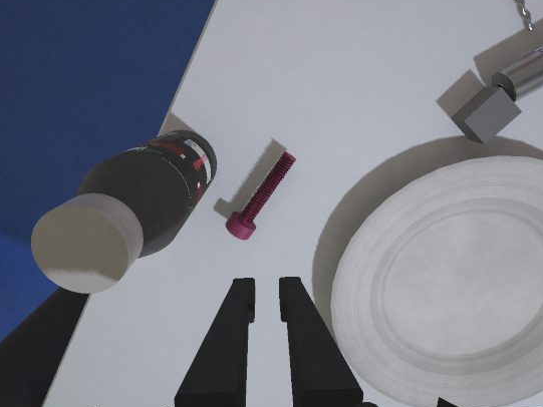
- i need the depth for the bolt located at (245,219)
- The camera is 22.9 centimeters from the bolt located at (245,219).
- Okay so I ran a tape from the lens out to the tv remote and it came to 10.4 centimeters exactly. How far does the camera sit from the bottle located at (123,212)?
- Depth: 11.4 centimeters.
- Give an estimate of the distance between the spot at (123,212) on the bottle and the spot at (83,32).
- roughly 95.7 centimeters
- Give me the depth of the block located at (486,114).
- About 20.3 centimeters.
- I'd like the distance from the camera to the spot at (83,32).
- Roughly 86.2 centimeters.
